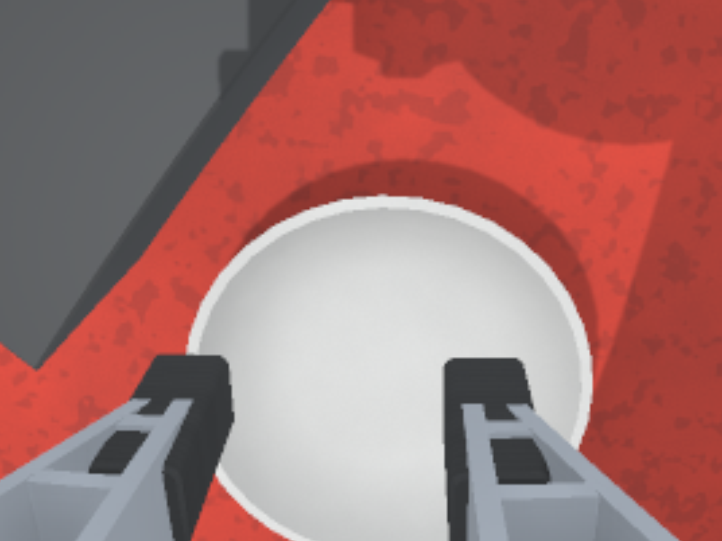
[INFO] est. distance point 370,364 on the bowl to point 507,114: 7.9 cm
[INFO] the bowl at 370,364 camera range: 25.1 cm
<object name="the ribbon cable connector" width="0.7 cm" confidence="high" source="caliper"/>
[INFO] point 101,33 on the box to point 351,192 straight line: 10.2 cm
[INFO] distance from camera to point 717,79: 22.6 cm
